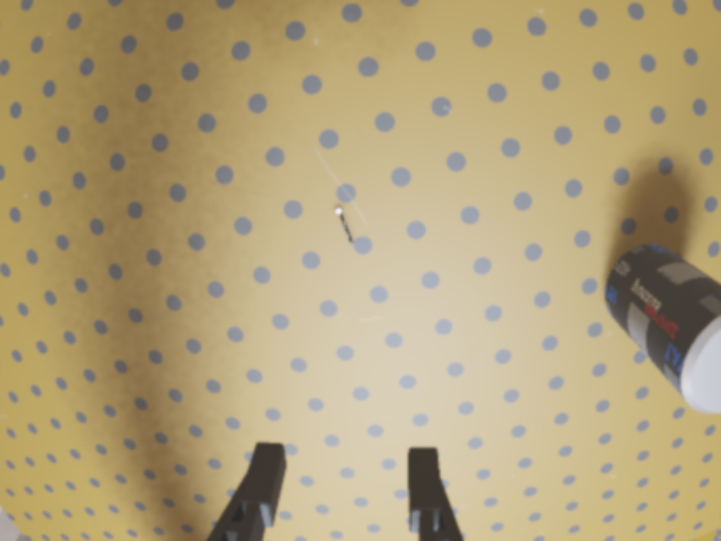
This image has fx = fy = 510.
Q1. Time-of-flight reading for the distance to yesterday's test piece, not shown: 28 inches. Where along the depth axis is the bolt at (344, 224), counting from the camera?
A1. 12.8 inches

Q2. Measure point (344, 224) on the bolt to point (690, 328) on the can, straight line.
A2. 8.4 inches

